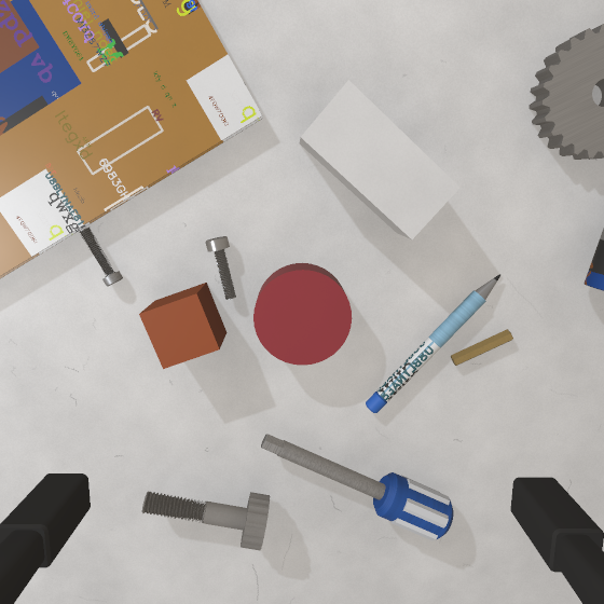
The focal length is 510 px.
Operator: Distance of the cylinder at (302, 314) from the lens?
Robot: 25.2 centimeters.
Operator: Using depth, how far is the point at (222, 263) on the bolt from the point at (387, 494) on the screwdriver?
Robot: 15.2 centimeters.
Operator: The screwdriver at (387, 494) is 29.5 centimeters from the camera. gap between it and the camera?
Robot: 29.5 centimeters.
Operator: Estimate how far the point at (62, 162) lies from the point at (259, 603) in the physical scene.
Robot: 29.6 centimeters.
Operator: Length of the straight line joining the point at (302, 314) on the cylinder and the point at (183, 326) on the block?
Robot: 6.1 centimeters.
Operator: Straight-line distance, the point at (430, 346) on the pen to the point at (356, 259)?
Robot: 6.5 centimeters.
